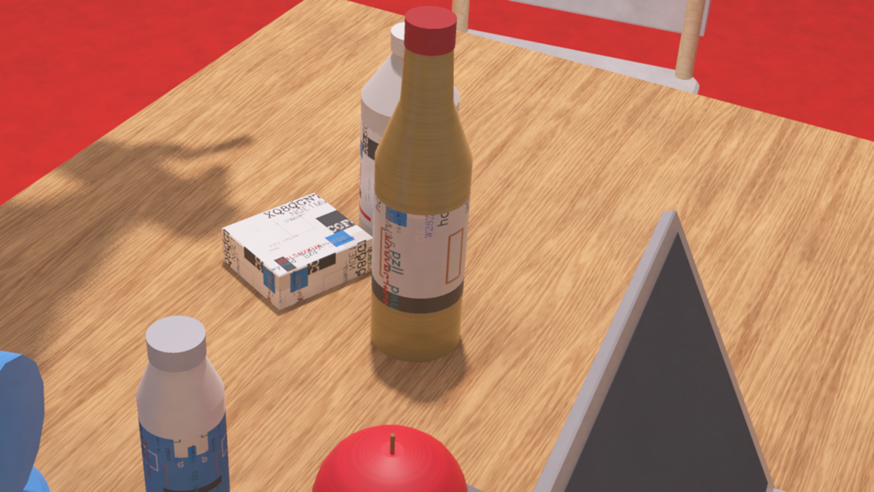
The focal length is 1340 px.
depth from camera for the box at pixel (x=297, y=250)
It's roughly 36.2 in from the lens.
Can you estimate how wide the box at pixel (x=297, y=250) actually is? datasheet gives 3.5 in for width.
You said it's 3.5 in.
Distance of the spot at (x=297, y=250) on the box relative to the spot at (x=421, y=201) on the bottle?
I get 5.8 in.
